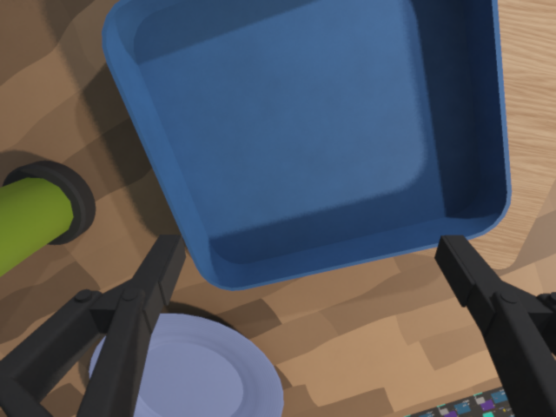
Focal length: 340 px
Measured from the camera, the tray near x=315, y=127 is 32.4 centimetres away.
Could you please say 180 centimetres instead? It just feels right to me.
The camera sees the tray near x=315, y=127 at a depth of 32.4 centimetres.
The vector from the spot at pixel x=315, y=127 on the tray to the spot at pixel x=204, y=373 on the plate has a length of 34.3 centimetres.
